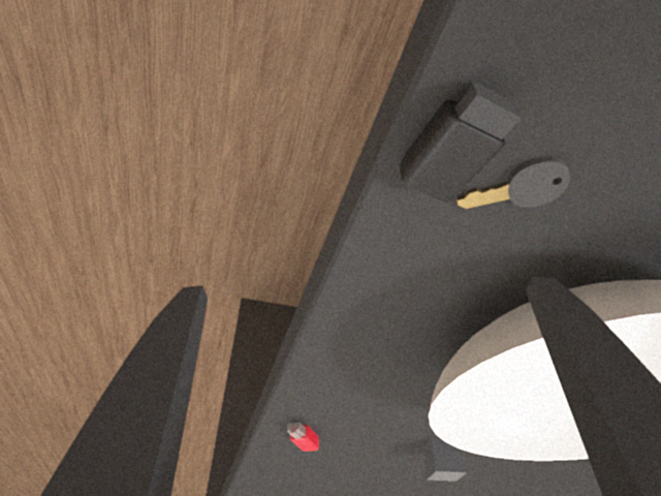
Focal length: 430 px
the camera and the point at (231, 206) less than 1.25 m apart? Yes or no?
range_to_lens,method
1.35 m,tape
no

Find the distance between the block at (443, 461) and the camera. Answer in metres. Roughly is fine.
0.47 m

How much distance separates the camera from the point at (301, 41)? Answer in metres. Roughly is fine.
0.98 m

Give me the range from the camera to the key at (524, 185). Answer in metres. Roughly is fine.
0.21 m

